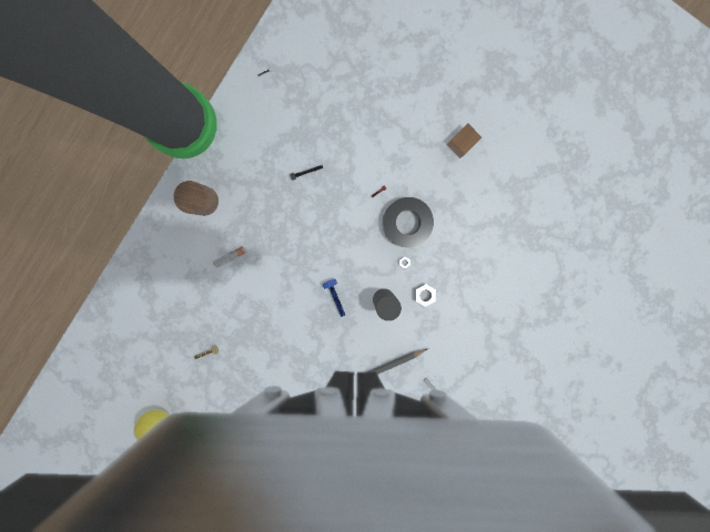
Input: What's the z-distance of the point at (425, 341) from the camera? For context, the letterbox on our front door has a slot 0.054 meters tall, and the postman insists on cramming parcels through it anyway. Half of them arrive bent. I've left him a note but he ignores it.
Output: Along the camera's viewing axis, the point at (425, 341) is 0.482 meters out.
